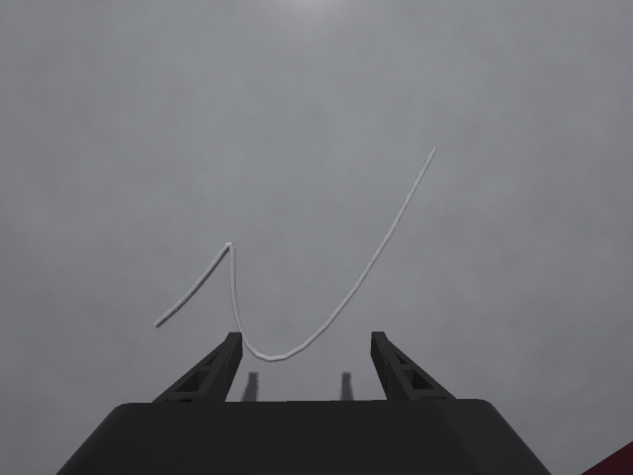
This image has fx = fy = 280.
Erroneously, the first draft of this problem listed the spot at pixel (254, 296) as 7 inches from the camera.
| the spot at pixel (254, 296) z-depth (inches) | 9 |
